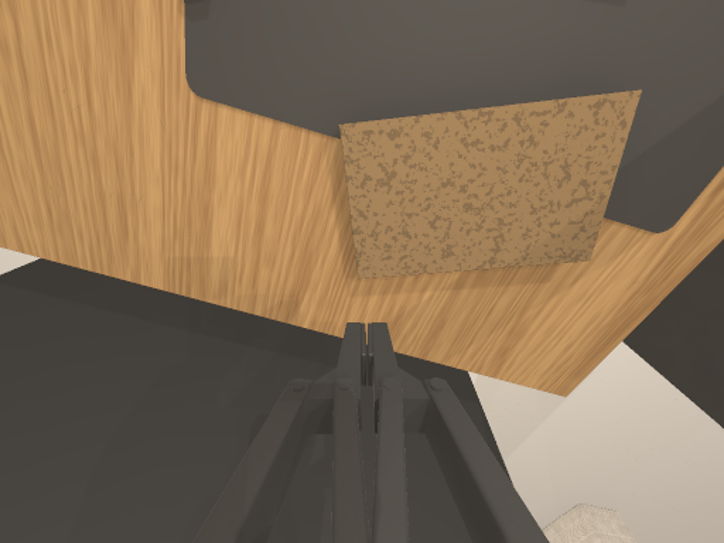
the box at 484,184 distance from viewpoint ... 0.19 m
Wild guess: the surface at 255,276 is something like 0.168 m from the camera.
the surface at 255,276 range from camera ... 0.256 m
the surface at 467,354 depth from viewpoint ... 0.294 m
